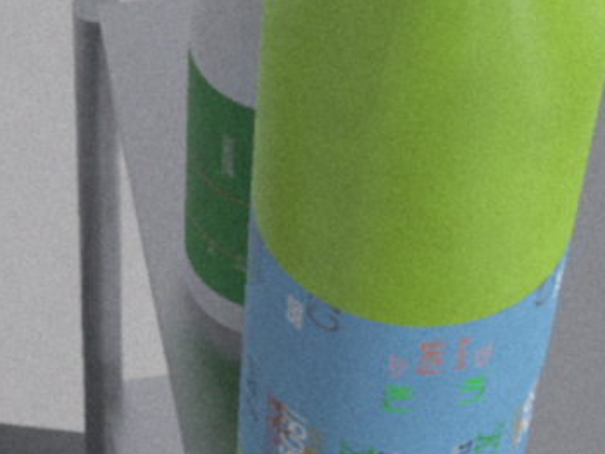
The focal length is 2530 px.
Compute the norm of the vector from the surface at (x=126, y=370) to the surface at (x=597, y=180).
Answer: Straight-line distance, the surface at (x=126, y=370) to the surface at (x=597, y=180): 146 centimeters.
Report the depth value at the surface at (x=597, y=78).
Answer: The surface at (x=597, y=78) has a depth from the camera of 62.7 centimeters.
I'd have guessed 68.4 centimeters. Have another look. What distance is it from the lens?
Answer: Seen from the camera, the surface at (x=597, y=78) lies at a depth of 62.7 centimeters.
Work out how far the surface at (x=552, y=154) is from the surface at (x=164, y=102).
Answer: Straight-line distance, the surface at (x=552, y=154) to the surface at (x=164, y=102): 31.1 centimeters.
